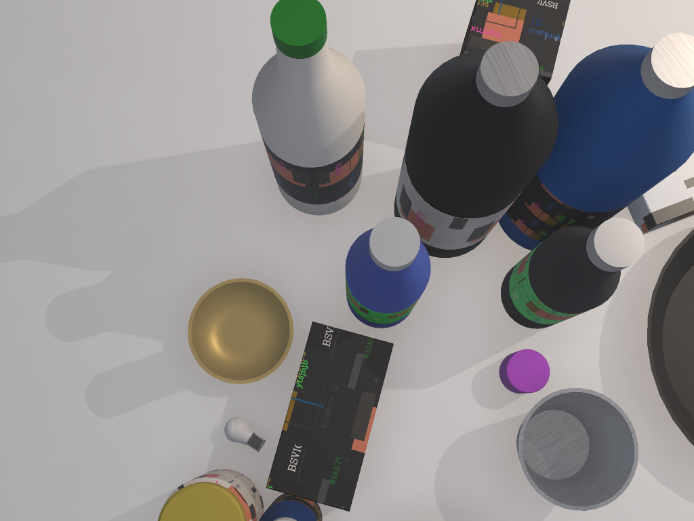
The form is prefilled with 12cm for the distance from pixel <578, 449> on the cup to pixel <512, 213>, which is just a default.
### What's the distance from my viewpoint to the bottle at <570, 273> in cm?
55.7 centimeters

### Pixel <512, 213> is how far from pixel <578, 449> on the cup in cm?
20.4 centimeters

